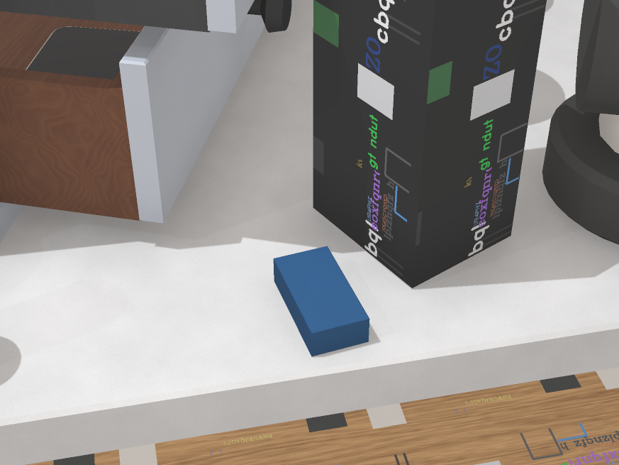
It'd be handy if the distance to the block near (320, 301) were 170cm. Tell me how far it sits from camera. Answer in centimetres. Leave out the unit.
46
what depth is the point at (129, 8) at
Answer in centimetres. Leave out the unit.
43.2
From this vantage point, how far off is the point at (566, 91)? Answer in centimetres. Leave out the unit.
62.3
